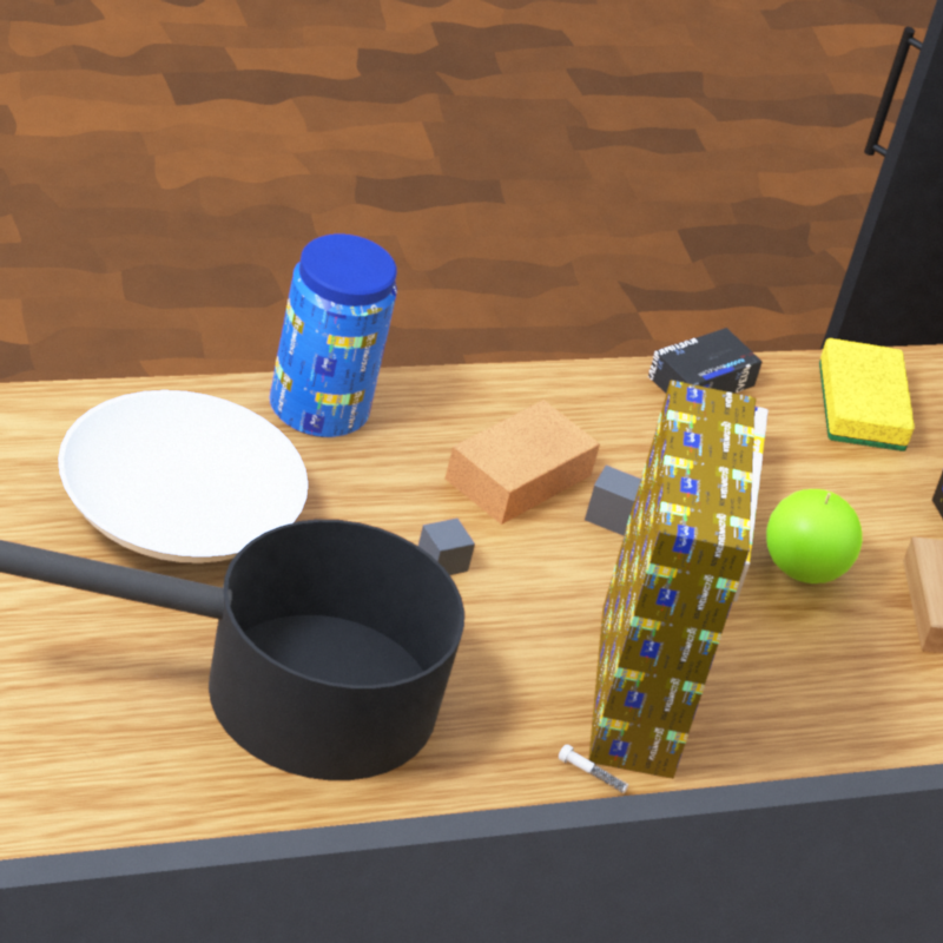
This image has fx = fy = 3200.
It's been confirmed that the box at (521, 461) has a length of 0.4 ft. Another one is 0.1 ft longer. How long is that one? 0.5 ft
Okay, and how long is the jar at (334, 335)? 0.6 ft
